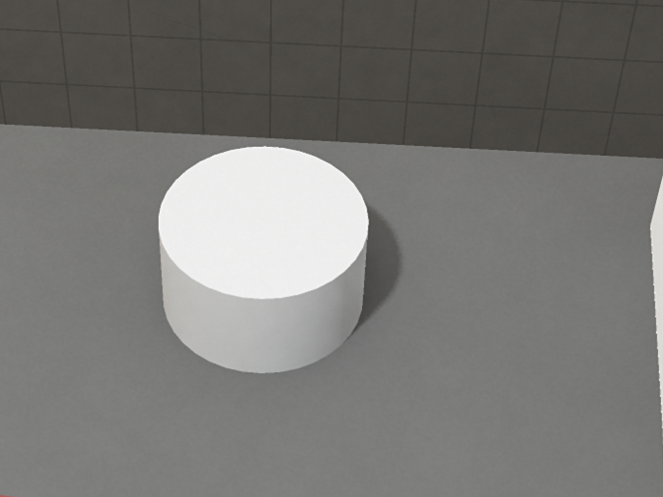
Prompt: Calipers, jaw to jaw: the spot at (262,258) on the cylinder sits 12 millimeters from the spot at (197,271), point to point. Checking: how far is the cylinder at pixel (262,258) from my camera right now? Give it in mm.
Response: 304 millimeters

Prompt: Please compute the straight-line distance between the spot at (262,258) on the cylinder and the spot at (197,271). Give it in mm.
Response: 12 millimeters

